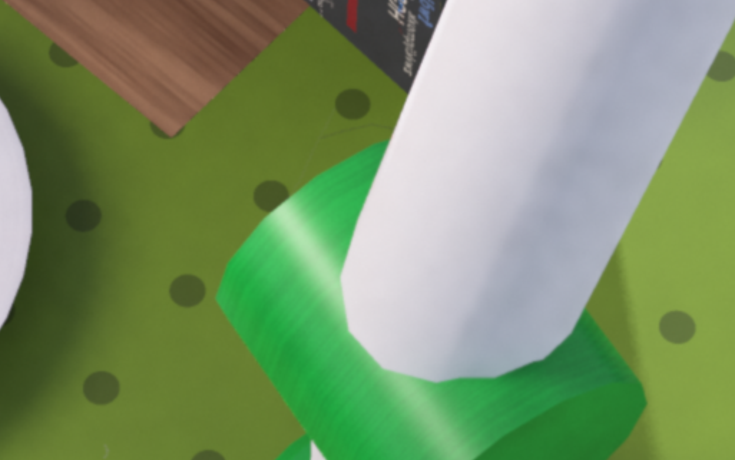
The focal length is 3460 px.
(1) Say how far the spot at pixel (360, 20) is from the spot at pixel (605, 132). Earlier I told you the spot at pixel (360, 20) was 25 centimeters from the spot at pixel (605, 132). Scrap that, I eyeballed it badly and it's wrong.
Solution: 30.2 centimeters
